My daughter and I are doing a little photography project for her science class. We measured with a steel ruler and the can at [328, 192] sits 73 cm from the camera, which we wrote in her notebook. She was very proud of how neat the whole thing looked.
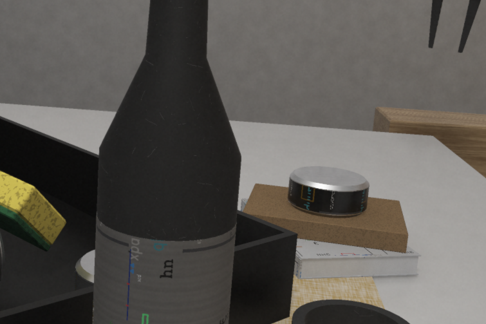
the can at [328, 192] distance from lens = 73 cm
